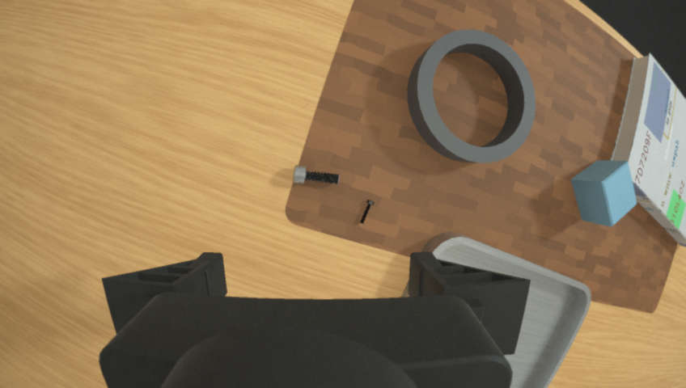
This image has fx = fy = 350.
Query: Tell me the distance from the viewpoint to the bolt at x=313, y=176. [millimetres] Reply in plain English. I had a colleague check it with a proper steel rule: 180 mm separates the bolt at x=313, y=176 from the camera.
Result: From what you told me, 180 mm.
